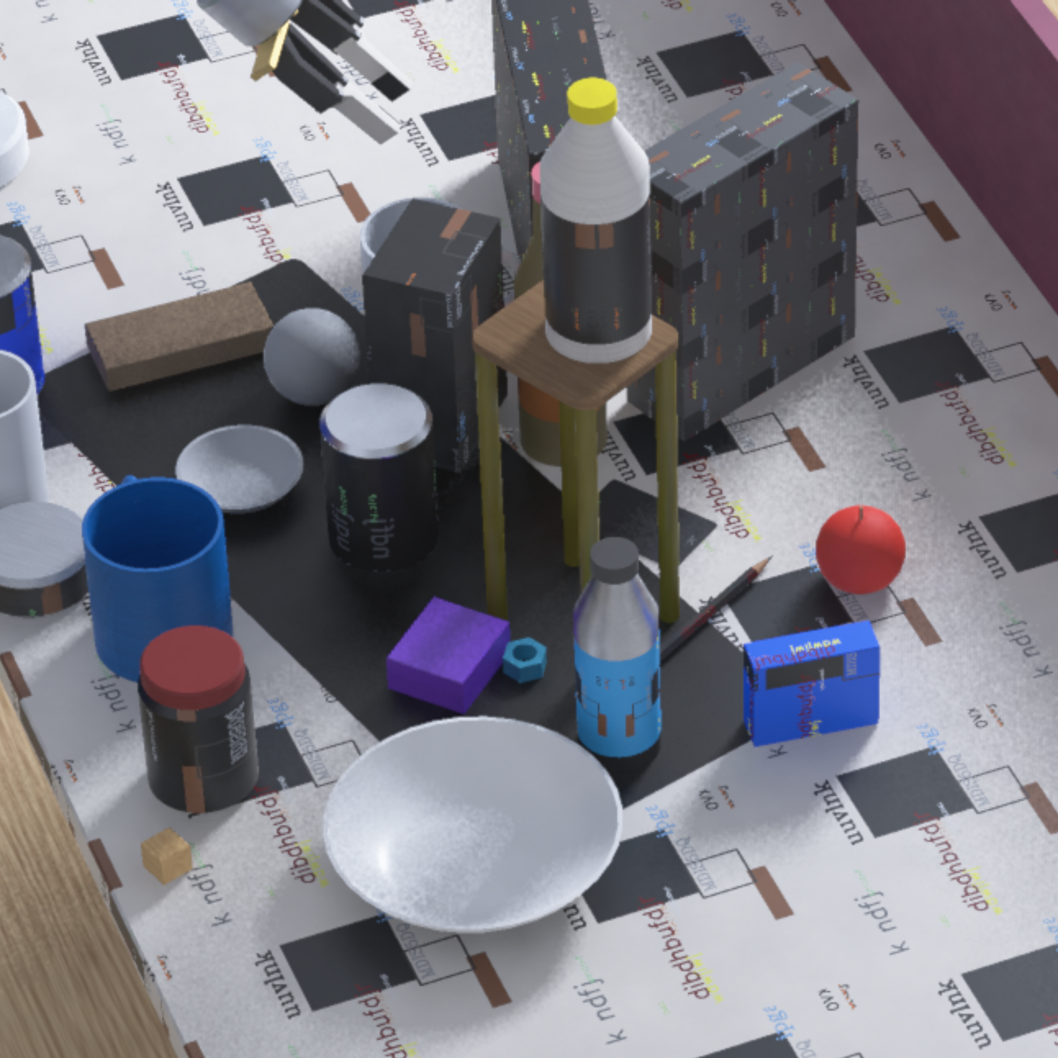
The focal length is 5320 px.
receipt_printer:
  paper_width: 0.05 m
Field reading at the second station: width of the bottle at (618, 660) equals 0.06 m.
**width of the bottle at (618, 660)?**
0.06 m

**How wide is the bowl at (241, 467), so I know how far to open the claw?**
0.1 m

